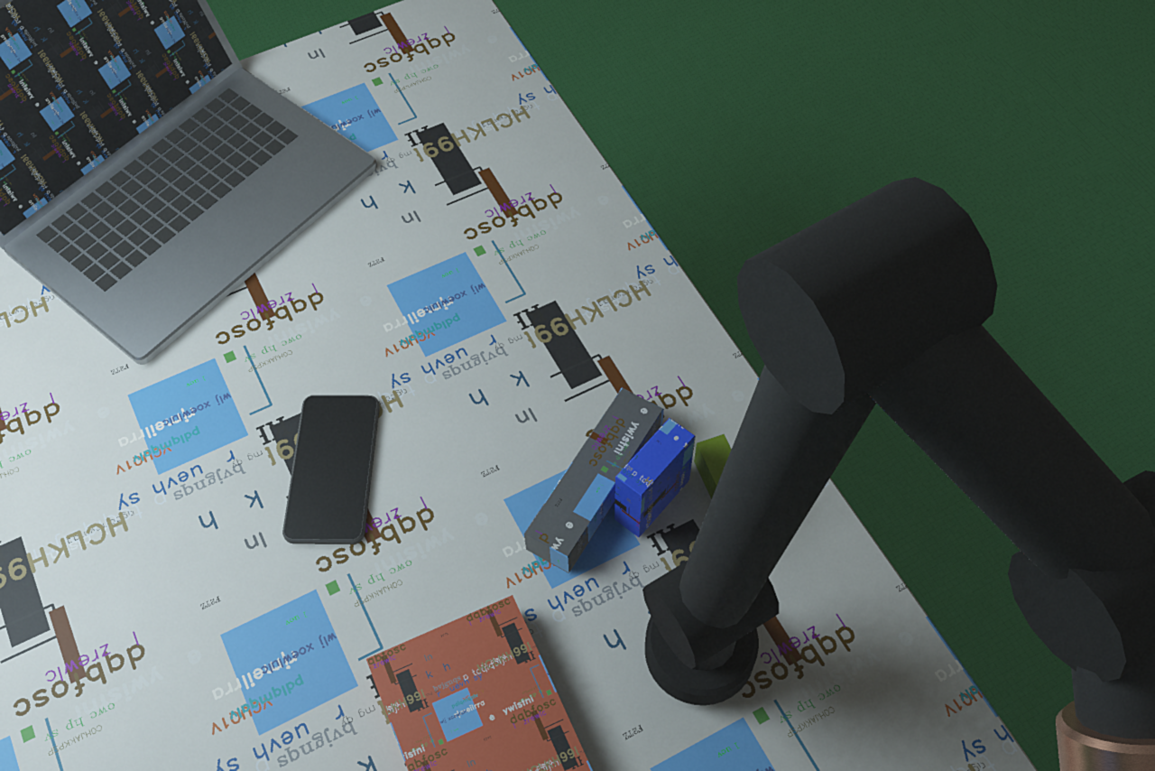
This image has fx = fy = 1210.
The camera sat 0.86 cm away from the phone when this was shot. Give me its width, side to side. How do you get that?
0.86 cm can't be right, so I'll go by the picture.
Depth ≈ 109.9 cm
Edges: (293, 465), (371, 474)
Span in the image = sqrt((371 - 293)^2 + (474 - 465)^2) = 79 px
True span = depth * span in the image / focal length = 109.9 * 79 / 1210 = 7.2 cm
